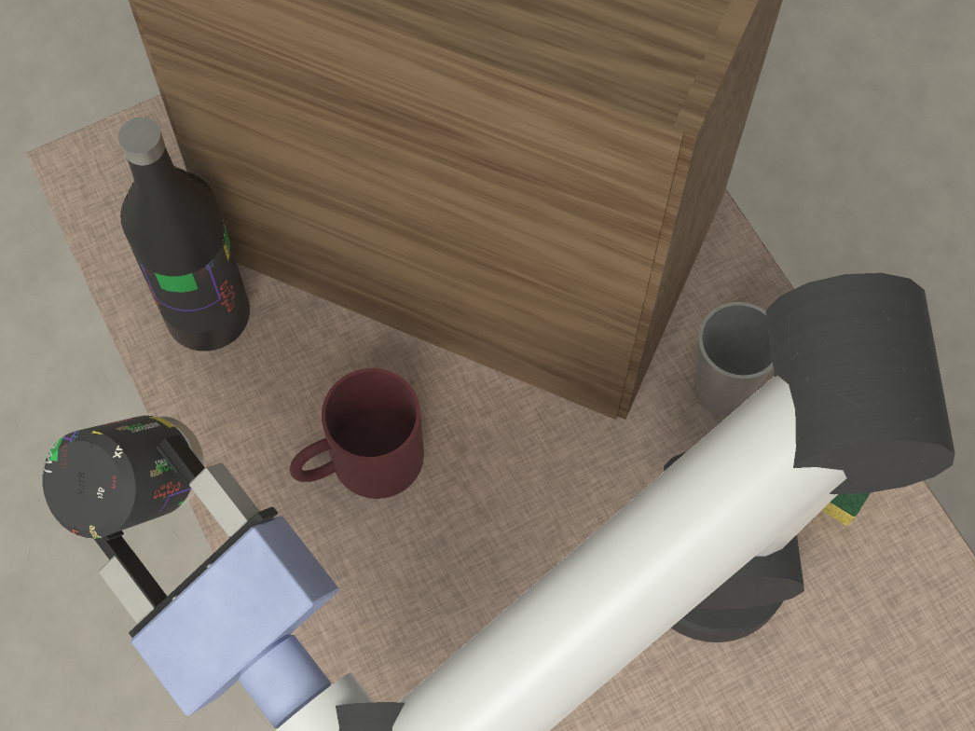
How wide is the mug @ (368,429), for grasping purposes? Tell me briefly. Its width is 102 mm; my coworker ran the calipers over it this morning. 102 mm wide.
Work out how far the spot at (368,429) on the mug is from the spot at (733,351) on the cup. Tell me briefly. 378 mm
